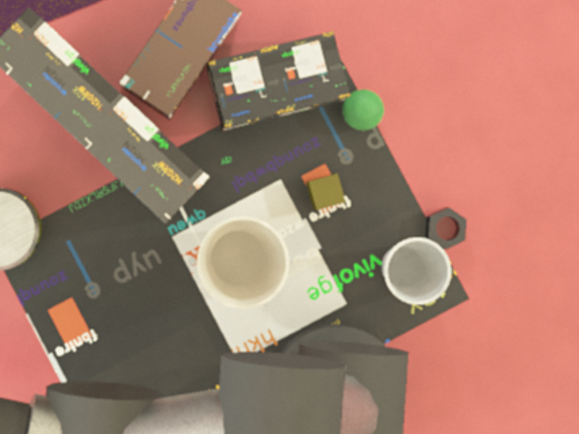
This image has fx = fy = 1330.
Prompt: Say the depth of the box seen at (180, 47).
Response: 133 cm

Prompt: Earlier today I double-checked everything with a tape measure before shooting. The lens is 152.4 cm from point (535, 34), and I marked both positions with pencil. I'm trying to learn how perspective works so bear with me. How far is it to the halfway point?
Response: 76.2 cm

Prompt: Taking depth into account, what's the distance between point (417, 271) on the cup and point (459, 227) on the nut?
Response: 6.7 cm

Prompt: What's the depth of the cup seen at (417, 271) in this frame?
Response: 151.1 cm

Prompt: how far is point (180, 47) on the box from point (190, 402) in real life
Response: 40.1 cm

